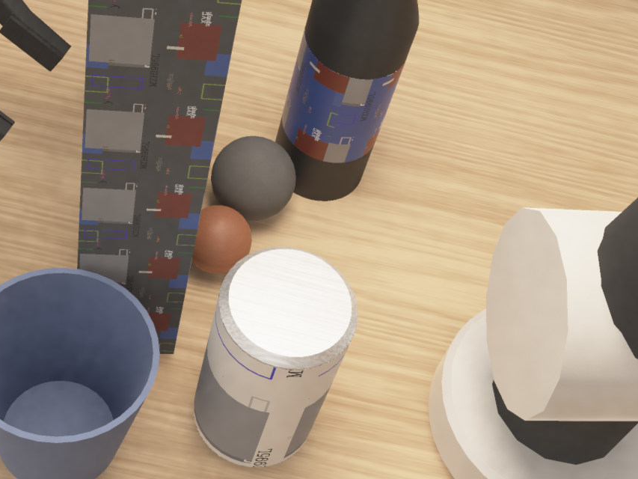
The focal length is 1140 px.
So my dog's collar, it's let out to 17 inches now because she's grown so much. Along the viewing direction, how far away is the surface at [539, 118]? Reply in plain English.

The range from the camera to the surface at [539, 118] is 31.4 inches.

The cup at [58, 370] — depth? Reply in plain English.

Seen from the camera, the cup at [58, 370] lies at a depth of 23.9 inches.

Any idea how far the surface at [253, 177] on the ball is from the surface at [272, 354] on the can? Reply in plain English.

The straight-line distance between the surface at [253, 177] on the ball and the surface at [272, 354] on the can is 6.8 inches.

